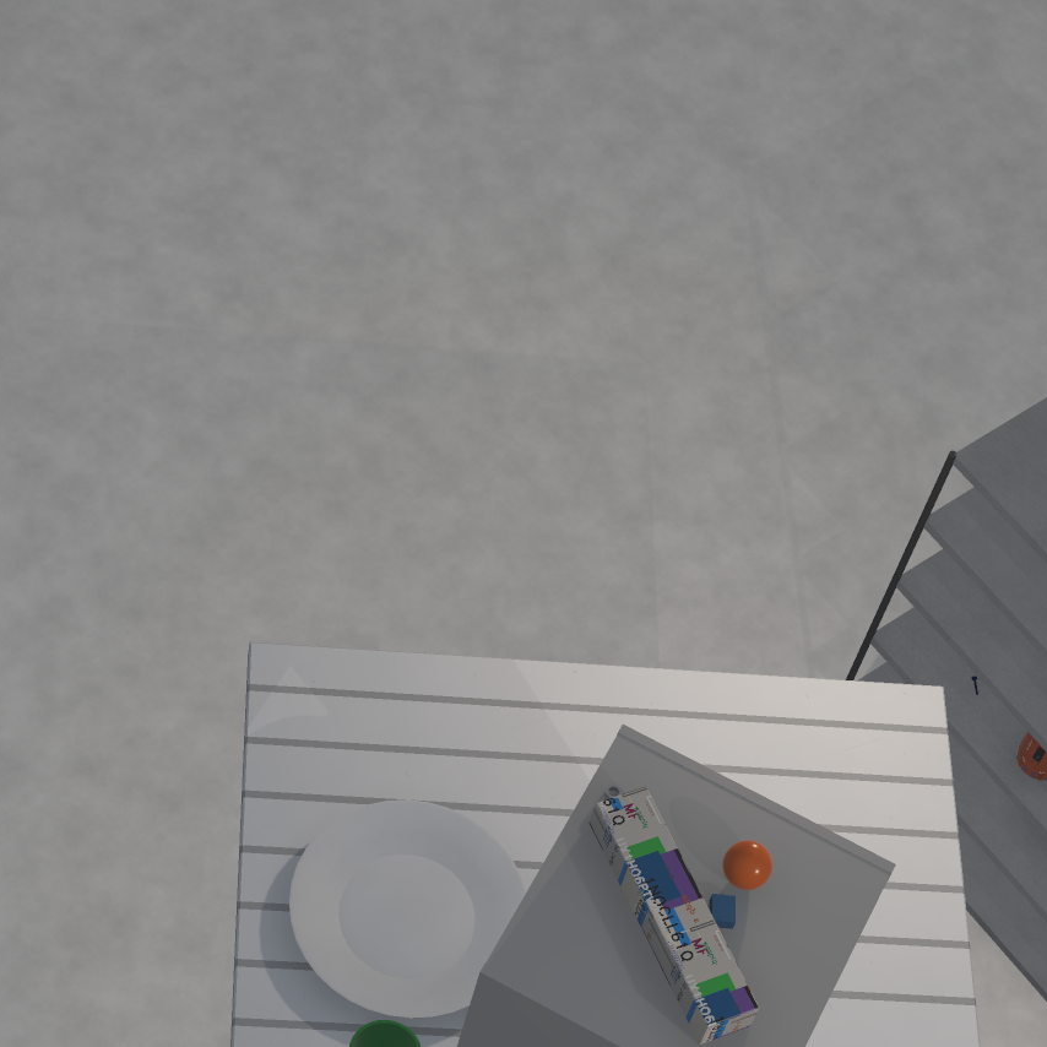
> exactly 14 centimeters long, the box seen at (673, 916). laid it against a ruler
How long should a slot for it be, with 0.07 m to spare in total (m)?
0.21 m
